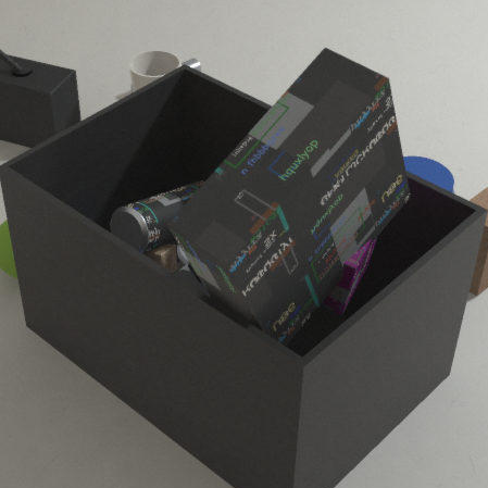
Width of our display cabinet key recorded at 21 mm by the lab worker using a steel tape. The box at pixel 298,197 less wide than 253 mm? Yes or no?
Yes
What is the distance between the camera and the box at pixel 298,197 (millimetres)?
731 mm
